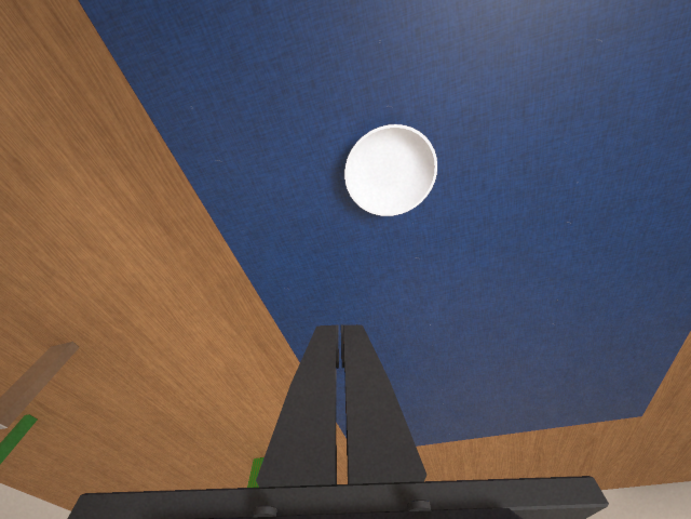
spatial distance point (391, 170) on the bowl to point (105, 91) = 122.5 centimetres
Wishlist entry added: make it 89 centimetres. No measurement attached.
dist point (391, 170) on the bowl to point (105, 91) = 122.5 centimetres
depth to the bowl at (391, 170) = 38.5 centimetres
